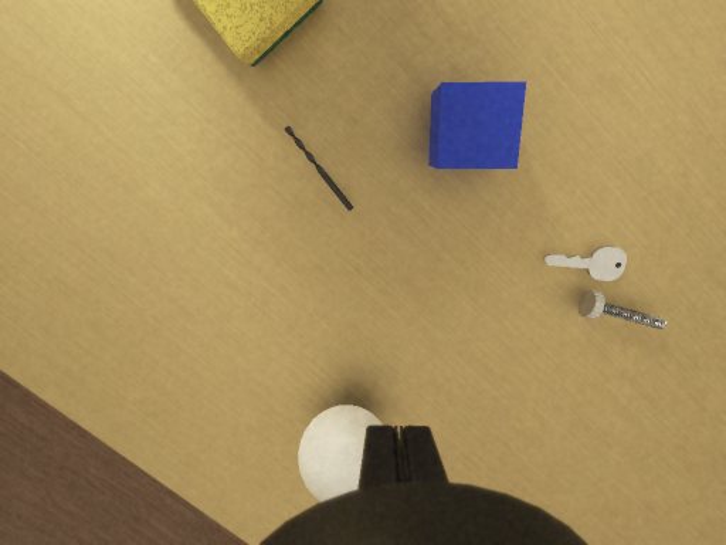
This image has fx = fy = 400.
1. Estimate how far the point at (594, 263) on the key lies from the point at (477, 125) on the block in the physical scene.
132 millimetres.
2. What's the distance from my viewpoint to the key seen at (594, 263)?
266 millimetres.
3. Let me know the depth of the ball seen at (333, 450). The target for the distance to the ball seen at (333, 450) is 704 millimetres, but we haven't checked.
256 millimetres.
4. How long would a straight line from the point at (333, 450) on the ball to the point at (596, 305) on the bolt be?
193 millimetres.
